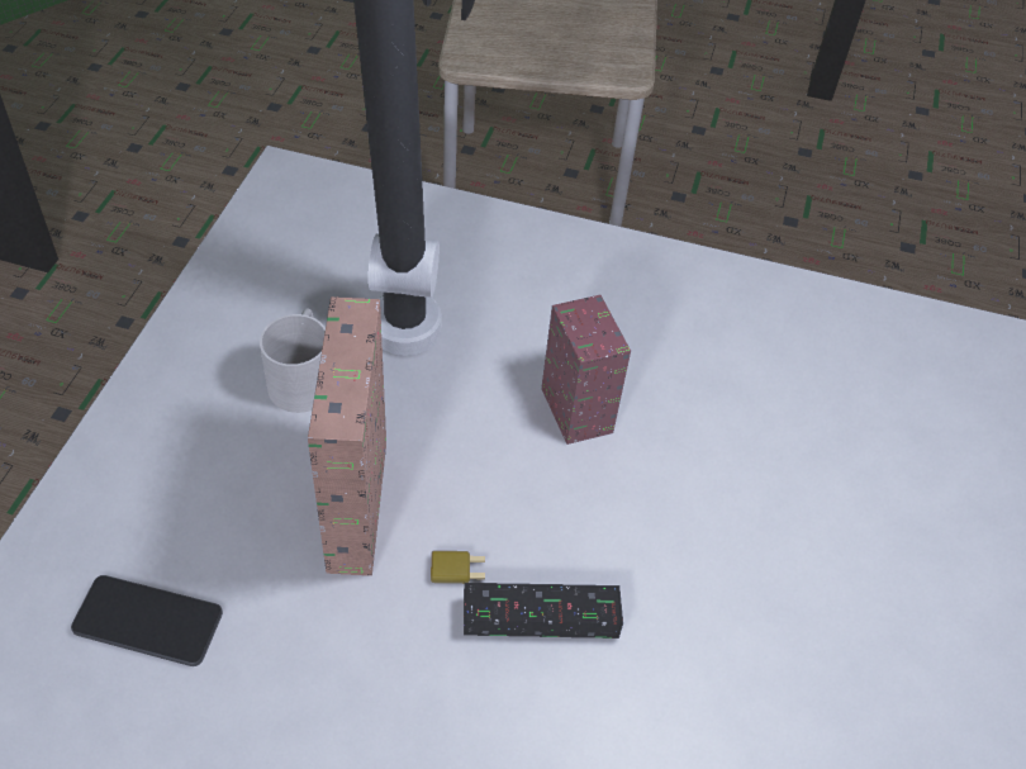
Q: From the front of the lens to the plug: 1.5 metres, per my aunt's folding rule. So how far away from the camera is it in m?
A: 1.5 metres.
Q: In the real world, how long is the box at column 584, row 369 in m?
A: 0.2 metres.
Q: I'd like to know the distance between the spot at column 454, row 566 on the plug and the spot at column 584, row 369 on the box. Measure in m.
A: 0.3 metres.
